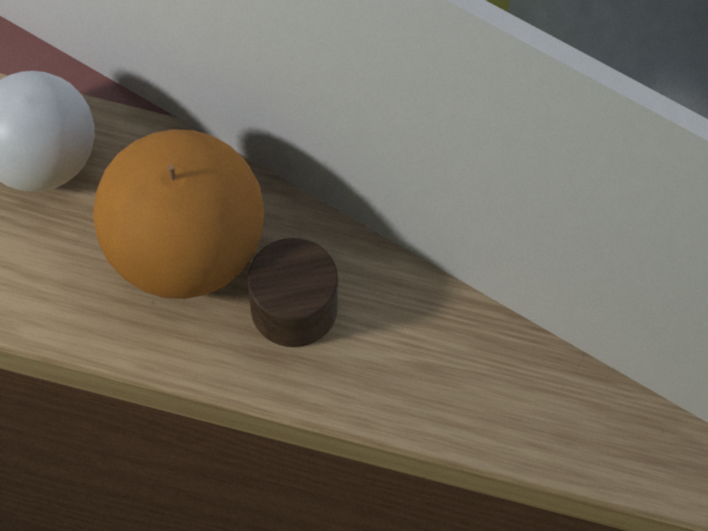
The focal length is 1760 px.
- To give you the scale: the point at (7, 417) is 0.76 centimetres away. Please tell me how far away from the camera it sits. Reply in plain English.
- I think there's been a mix-up: it looks like 171 centimetres, not 0.76 centimetres.
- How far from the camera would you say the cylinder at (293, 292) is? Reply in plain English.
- 79.2 centimetres.
